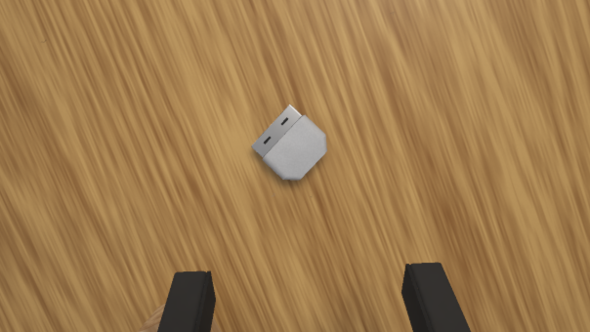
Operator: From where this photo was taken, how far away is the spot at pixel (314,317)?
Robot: Roughly 8.8 inches
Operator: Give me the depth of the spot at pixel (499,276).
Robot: Roughly 8.5 inches
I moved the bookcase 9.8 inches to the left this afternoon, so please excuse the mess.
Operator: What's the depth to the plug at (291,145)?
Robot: Roughly 8 inches
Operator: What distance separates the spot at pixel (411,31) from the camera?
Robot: Roughly 8 inches
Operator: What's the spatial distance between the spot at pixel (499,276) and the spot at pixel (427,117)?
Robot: Roughly 3.6 inches
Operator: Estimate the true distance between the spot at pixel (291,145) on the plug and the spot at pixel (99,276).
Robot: Roughly 5.1 inches
